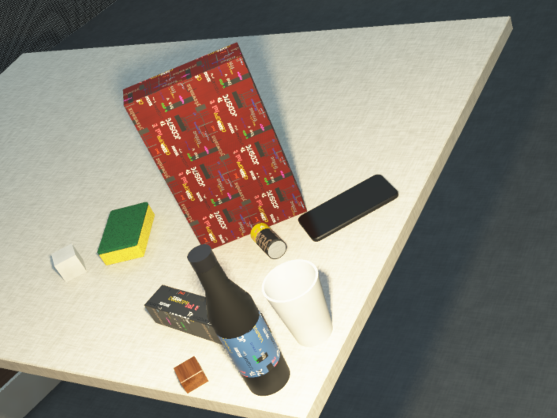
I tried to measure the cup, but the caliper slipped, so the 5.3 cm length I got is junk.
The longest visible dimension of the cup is 11.6 cm.
